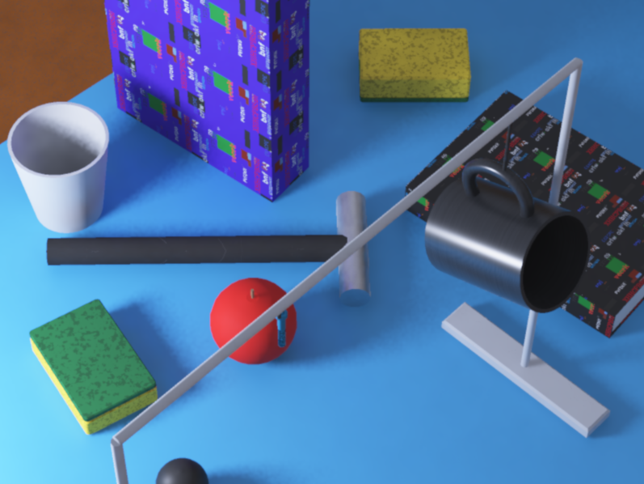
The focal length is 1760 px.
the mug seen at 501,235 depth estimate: 1.23 meters
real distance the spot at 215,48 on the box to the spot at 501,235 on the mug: 0.39 meters
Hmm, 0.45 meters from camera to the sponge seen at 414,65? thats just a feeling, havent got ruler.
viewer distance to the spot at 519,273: 1.22 meters
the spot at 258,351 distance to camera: 1.47 meters
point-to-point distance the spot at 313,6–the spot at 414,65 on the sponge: 0.15 meters
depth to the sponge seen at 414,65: 1.68 meters
